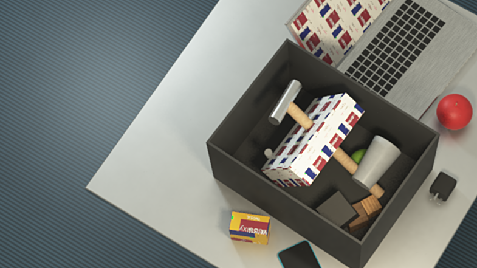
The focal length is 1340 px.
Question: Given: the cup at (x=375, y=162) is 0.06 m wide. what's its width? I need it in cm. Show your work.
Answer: Physical size ≈ 6.0 cm (your figure)
So the width is 6.0 cm.
